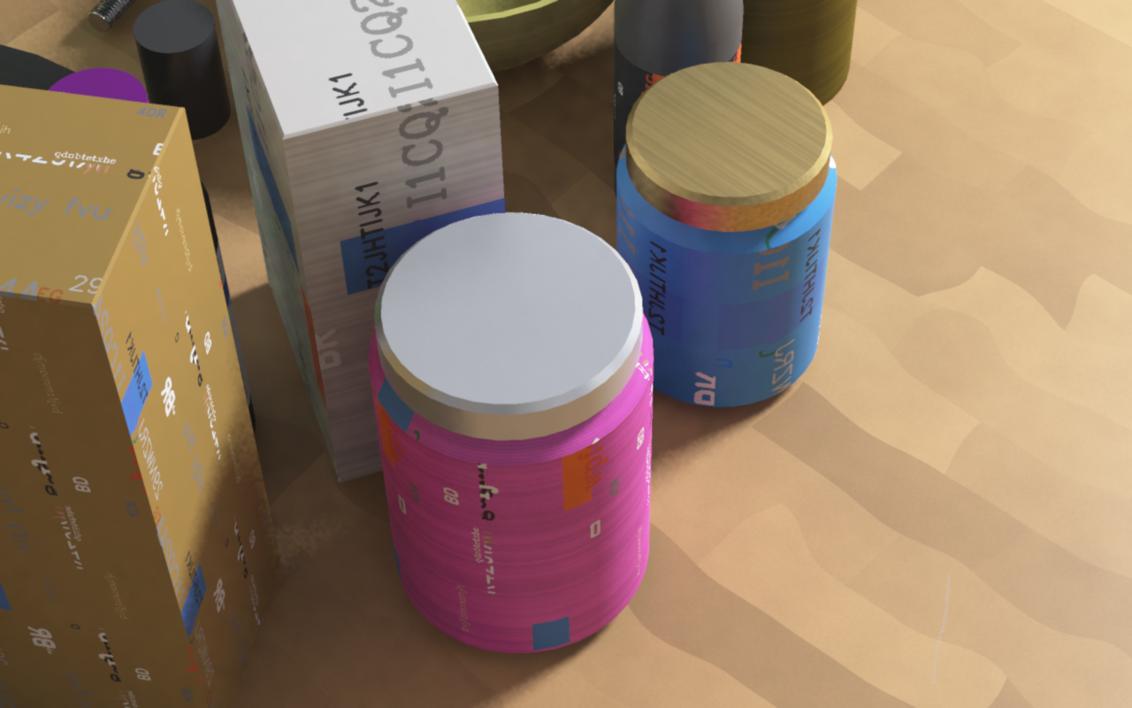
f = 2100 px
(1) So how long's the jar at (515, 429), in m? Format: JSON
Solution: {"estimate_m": 0.136}
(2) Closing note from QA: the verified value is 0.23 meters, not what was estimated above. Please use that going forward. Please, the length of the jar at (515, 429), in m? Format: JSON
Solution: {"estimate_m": 0.23}
